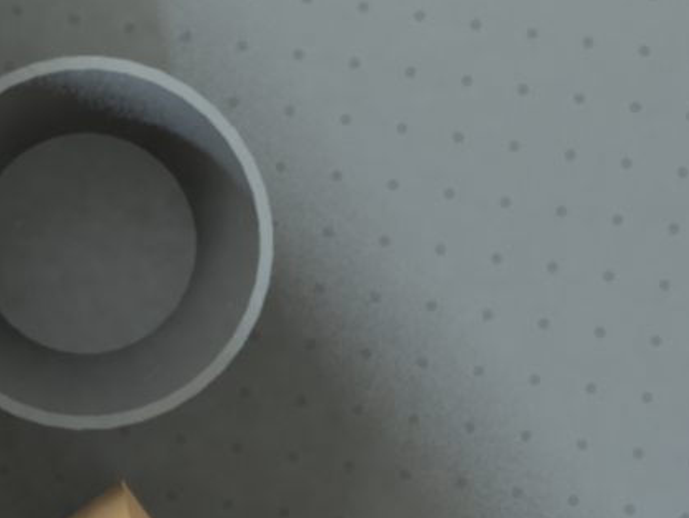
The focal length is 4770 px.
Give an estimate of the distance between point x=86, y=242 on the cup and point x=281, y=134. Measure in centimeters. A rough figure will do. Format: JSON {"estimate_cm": 6}
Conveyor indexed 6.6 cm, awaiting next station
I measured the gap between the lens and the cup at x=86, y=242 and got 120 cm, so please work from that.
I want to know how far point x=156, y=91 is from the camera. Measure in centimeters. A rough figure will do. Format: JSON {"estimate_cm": 113}
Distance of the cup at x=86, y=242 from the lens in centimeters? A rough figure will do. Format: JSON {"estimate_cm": 120}
